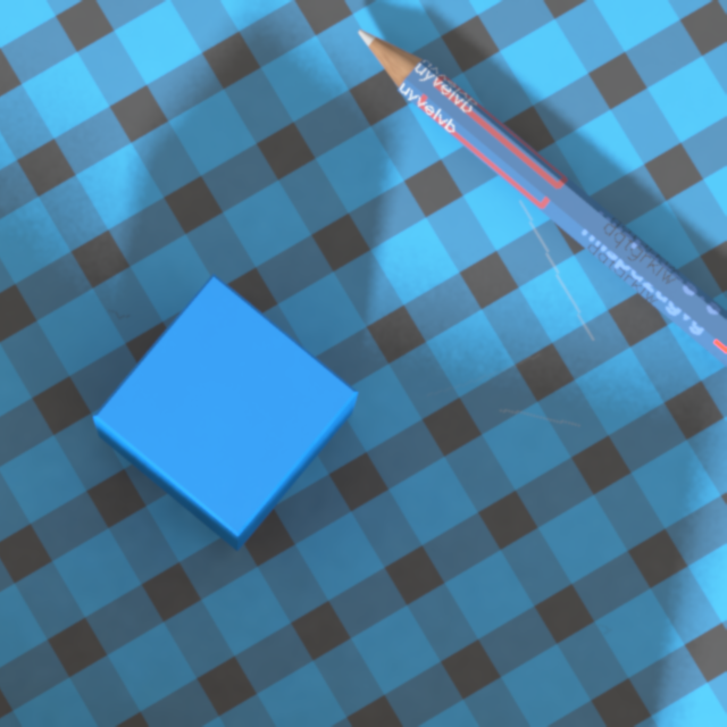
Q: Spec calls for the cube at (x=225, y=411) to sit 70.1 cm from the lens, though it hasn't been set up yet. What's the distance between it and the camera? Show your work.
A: True size ≈ 4.2 cm
Edge pixels: (150, 349), (300, 474)
Size in pixels = √((300 - 150)² + (474 - 349)²) = 195 px
Focal length ≈ 3960 px
Depth = focal length · true size / size in pixels = 3960 · 4.2 / 195 = 85.3 cm
